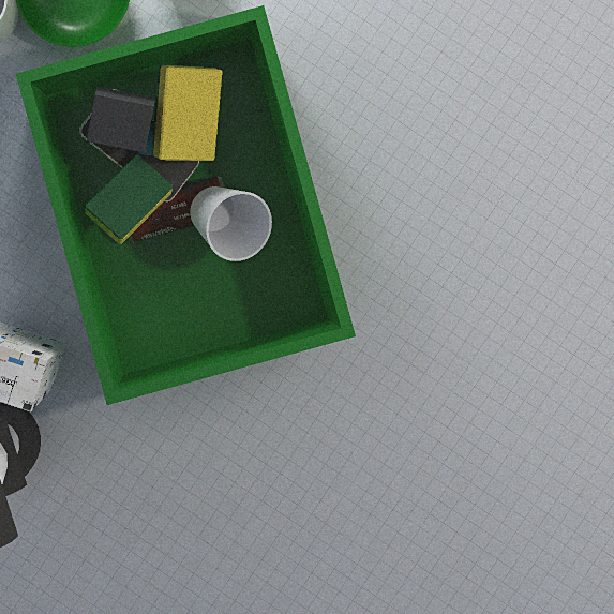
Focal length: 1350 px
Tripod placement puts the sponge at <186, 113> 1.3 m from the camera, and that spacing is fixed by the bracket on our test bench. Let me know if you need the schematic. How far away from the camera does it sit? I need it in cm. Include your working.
Distance from the camera ≈ 130.0 cm (given)
Answer: 130.0 cm
